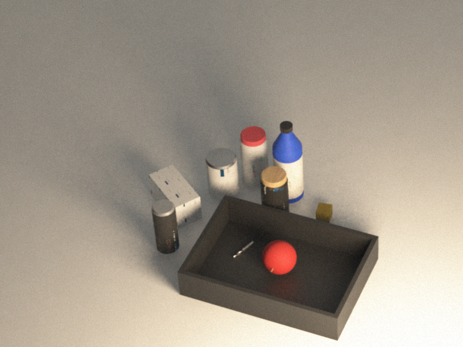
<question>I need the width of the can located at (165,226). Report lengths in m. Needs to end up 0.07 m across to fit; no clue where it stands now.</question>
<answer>0.05</answer>
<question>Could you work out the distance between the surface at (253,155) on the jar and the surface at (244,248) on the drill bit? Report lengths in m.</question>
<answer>0.23</answer>
